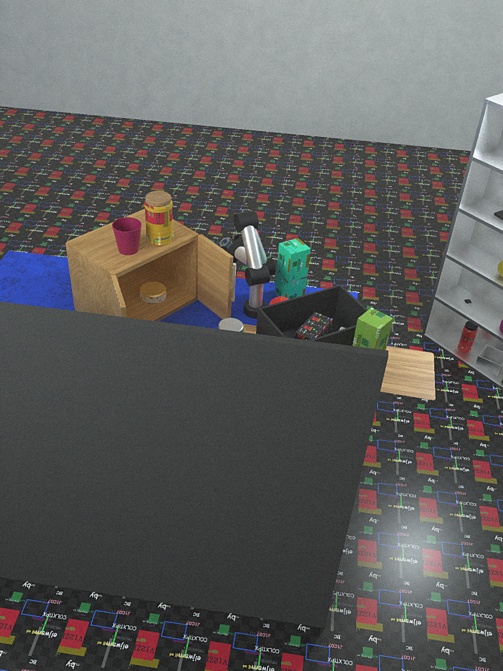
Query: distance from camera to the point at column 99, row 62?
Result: 4.8 meters
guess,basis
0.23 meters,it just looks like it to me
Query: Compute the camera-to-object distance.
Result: 4.8 meters
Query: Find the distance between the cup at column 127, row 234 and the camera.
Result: 1.97 meters
